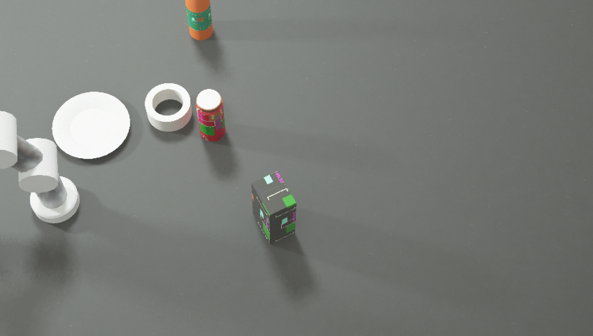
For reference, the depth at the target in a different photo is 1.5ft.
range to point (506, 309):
6.6ft.
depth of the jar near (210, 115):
6.8ft.
